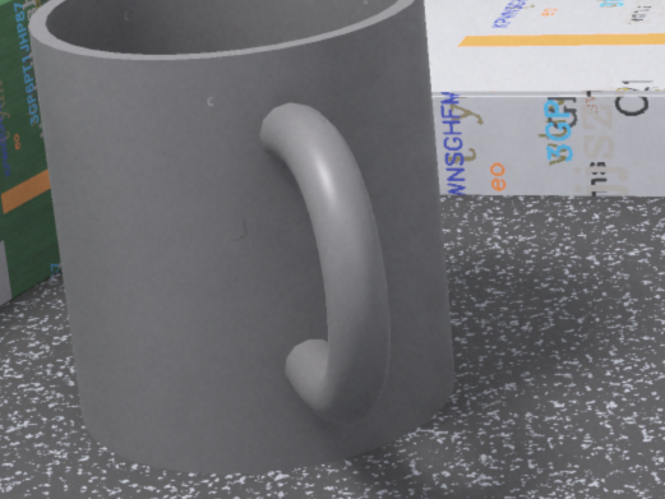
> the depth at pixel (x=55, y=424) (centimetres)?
46.4cm
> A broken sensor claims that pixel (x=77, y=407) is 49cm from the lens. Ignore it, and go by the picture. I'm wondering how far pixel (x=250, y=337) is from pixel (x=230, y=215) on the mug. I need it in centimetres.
2.3cm
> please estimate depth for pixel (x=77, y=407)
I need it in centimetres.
47.1cm
